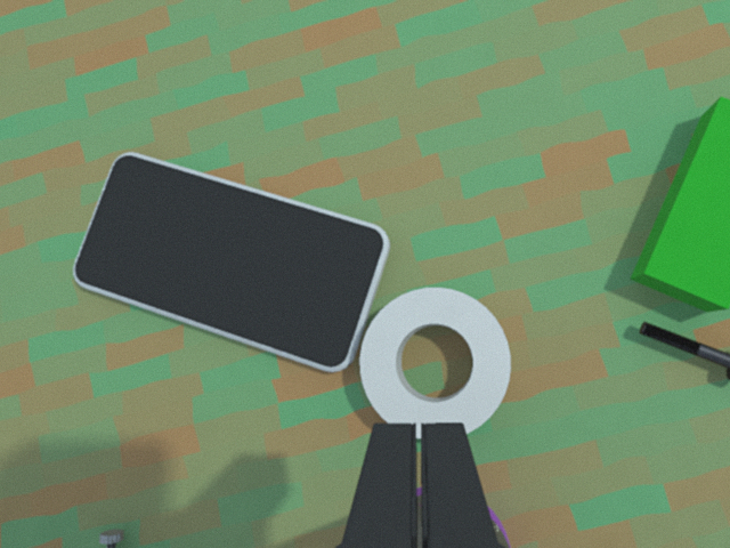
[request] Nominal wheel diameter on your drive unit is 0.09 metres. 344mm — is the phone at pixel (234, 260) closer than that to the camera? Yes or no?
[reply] Yes.
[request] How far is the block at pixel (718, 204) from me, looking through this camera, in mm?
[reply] 213
